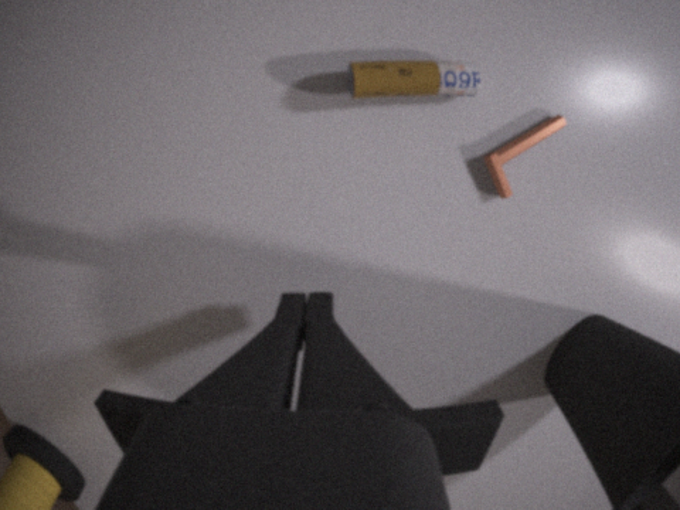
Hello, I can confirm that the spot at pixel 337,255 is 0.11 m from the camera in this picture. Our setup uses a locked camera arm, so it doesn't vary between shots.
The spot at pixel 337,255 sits 0.11 m from the camera.
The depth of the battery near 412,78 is 0.08 m.
